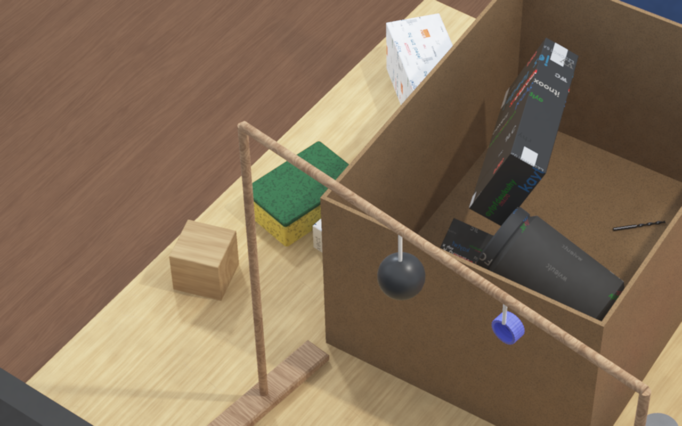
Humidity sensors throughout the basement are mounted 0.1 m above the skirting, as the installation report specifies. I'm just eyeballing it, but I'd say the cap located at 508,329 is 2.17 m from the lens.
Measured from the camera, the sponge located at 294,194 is 2.04 m away.
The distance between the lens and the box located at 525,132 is 1.83 m.
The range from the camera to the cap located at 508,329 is 1.52 m.
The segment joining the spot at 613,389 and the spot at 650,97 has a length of 0.38 m.
